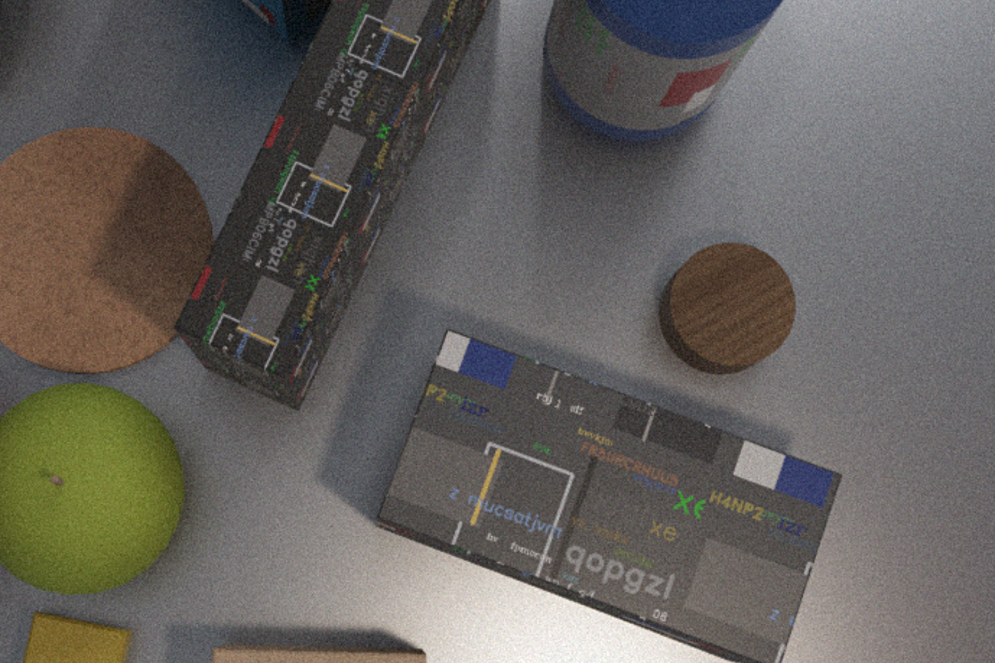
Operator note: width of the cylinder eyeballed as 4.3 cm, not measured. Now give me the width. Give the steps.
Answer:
Distance from the camera ≈ 57.2 cm
Edges: (679, 357), (775, 261)
Span in the image = √((775 − 679)² + (357 − 261)²) = 136 px
Focal length ≈ 1650 px
Actual span = distance from the camera × span in the image ÷ focal length = 57.2 × 136 ÷ 1650 = 4.7 cm
